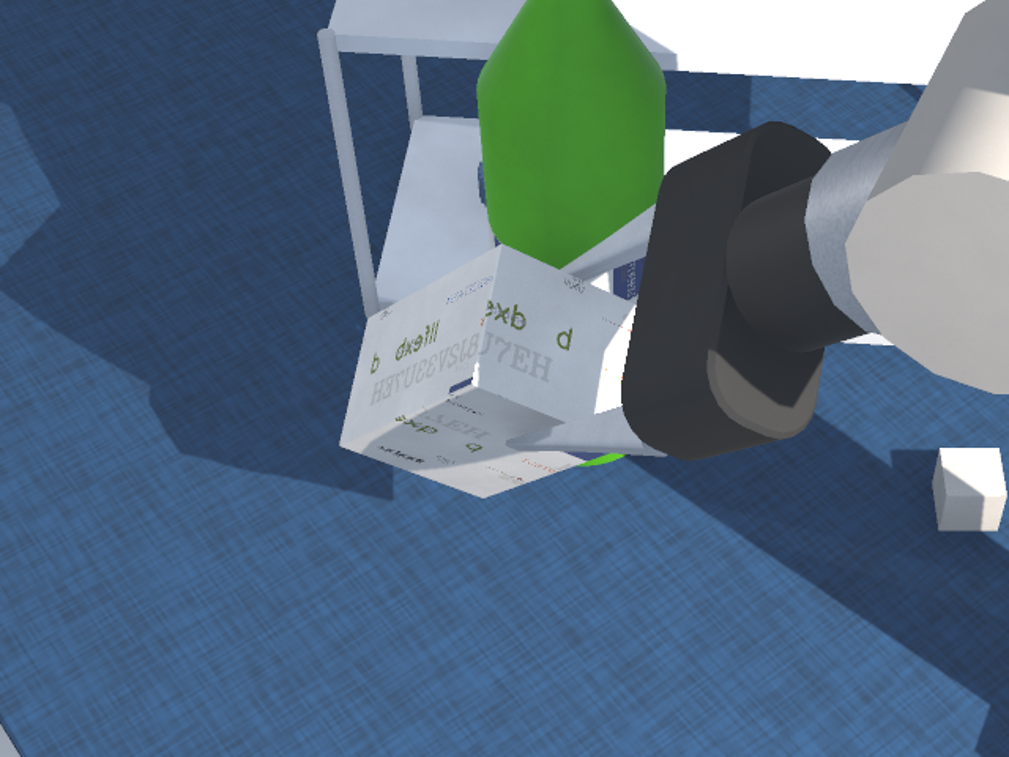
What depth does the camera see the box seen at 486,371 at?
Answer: 0.747 m.
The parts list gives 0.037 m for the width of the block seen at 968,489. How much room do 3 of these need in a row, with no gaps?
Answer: 0.111 m.
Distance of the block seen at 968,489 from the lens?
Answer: 0.92 m.
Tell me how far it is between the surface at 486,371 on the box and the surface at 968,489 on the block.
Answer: 0.299 m.
